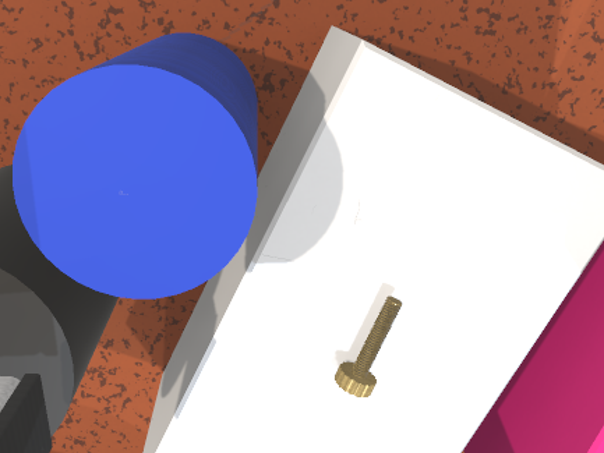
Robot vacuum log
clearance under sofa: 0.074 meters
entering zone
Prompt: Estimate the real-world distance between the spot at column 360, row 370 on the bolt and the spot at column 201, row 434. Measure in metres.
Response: around 0.033 meters

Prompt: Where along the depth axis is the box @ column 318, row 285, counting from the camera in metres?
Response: around 0.121 meters

